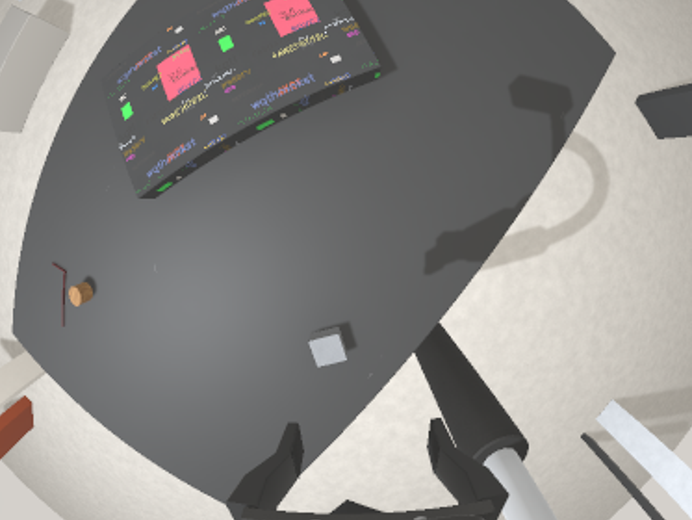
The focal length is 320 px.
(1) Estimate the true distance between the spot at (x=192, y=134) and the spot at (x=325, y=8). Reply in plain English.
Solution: The distance is about 15.8 cm.
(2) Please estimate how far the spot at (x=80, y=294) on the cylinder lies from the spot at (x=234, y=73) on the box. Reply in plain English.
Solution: Somewhere around 28.5 cm.
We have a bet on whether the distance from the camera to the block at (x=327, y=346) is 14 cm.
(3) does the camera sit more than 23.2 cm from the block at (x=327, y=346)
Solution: Yes
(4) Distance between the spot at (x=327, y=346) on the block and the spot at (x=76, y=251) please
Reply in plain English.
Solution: approx 31.8 cm
